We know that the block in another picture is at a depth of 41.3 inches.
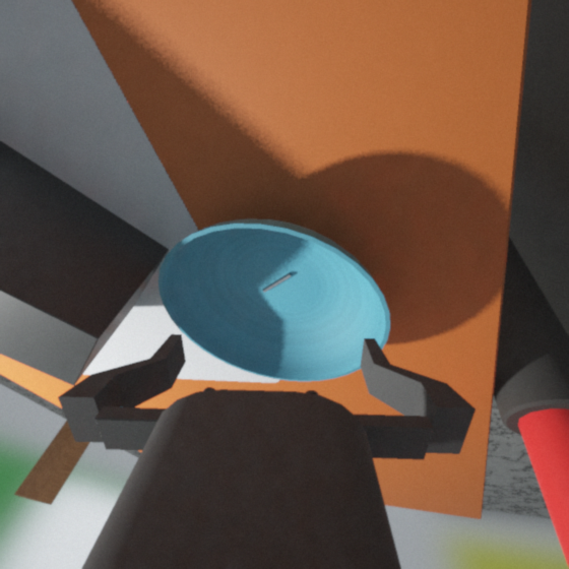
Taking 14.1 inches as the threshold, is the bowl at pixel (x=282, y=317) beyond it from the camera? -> No.
